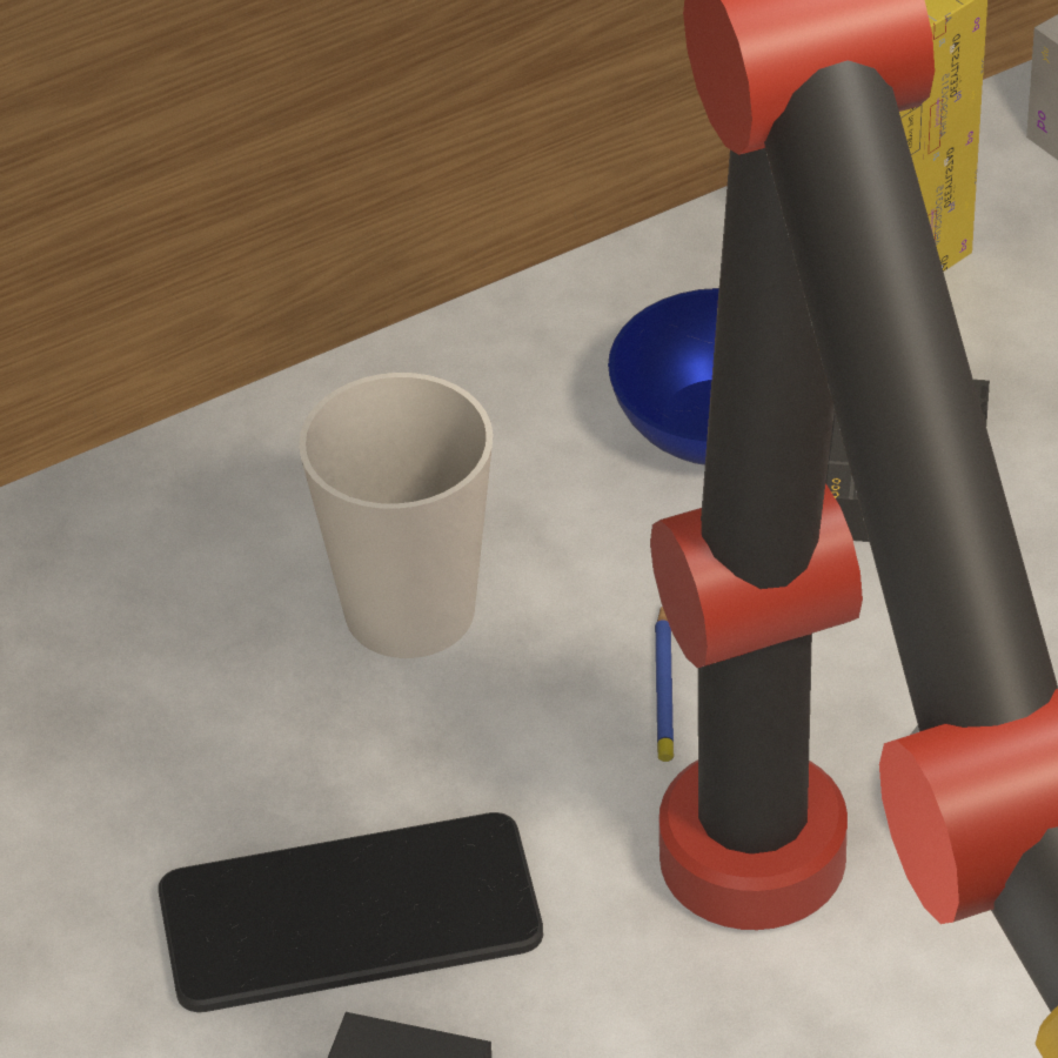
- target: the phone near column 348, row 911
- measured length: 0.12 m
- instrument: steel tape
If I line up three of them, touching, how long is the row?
0.36 m

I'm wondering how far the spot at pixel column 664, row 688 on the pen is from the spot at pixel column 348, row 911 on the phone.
0.14 m

